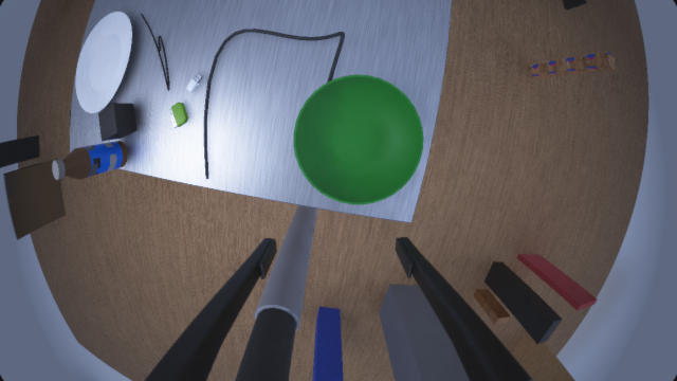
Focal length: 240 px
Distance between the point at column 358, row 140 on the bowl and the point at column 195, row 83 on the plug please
roughly 27.2 cm
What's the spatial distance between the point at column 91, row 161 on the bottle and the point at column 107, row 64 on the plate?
Close to 22.7 cm.
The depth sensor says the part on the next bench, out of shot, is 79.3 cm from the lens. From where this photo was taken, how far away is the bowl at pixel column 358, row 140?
Maybe 33.9 cm.
